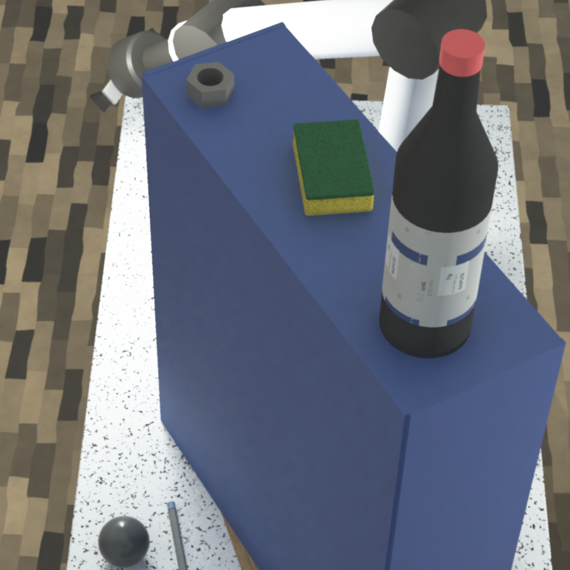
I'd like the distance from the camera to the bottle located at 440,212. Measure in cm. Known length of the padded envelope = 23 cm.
122.5
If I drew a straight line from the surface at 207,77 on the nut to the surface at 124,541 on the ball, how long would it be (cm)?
54.4
